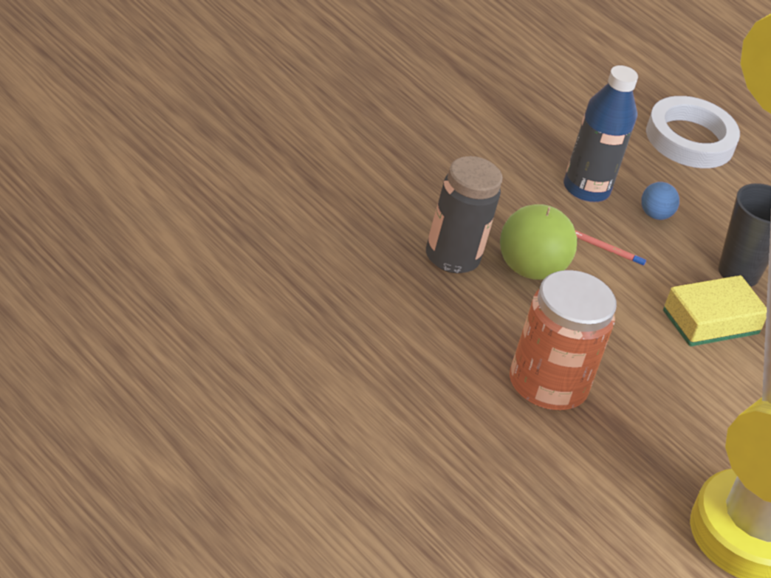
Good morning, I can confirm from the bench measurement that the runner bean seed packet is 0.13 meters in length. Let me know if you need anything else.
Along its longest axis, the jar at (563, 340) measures 0.14 meters.
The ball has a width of 0.04 meters.
